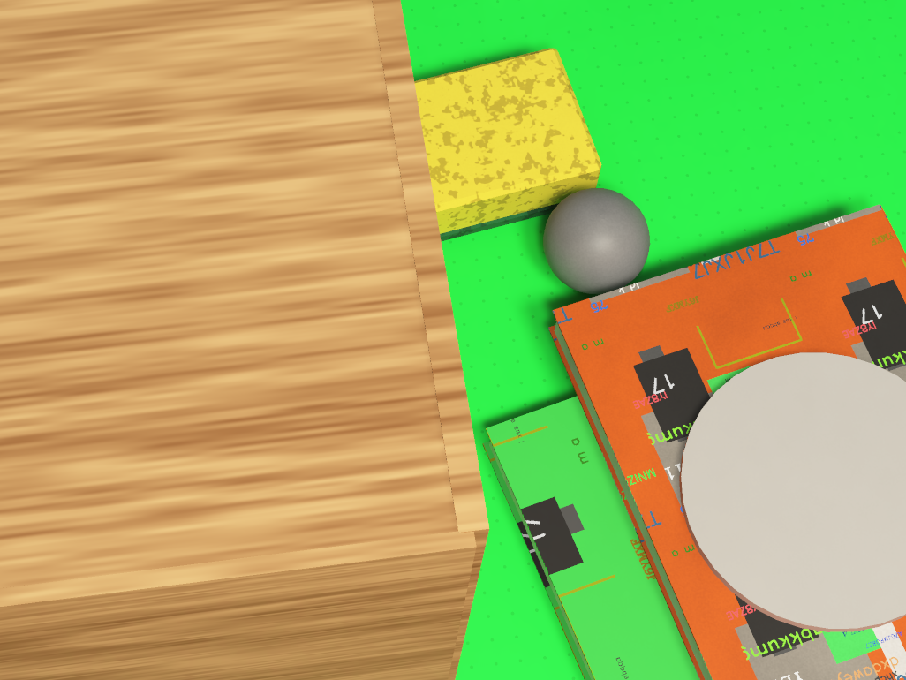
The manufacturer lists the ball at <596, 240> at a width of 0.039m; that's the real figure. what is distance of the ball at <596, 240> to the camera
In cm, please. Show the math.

Real size = 3.9 cm (your figure)
Edge pixels: (543, 241), (649, 241)
Apparent size = 649 - 543 = 106 px
Focal length ≈ 2150 px
Depth = focal length · real size / apparent size = 2150 · 3.9 / 106 = 79.1 cm
